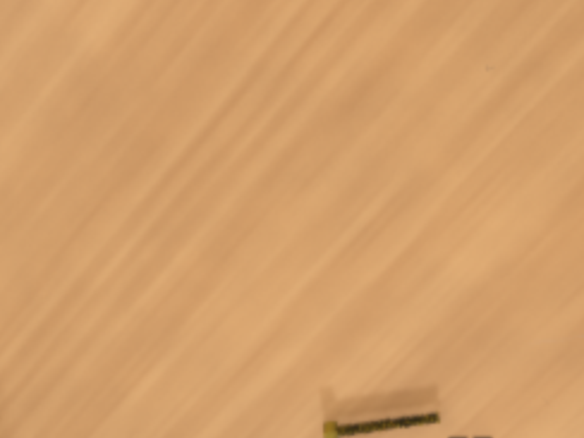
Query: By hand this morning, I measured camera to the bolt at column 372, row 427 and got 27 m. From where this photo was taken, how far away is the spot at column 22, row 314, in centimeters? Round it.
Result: 27 cm.
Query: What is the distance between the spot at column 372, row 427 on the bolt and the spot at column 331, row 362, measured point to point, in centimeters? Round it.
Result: 2 cm.
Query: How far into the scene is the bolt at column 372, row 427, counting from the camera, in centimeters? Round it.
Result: I think there's been a mix-up: it looks like 27 cm, not 27 m.
